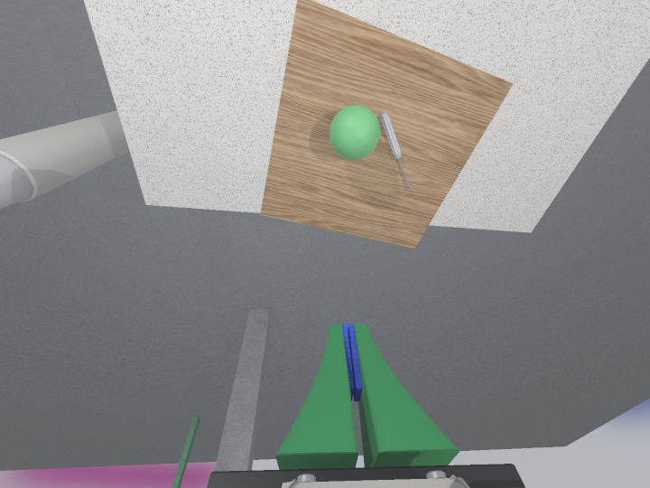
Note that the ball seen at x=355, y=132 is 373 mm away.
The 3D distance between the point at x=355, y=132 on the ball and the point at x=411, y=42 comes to 161 mm.
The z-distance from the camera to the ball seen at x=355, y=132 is 373 mm.
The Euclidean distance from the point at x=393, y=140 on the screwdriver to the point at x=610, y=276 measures 2742 mm.
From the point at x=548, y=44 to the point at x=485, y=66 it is 95 mm.
